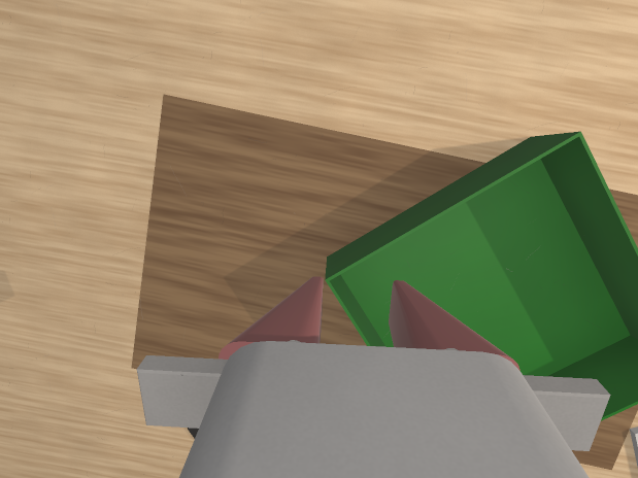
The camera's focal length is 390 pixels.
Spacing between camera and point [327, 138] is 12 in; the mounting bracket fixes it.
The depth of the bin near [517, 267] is 12 in.
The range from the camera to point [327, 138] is 12 in.
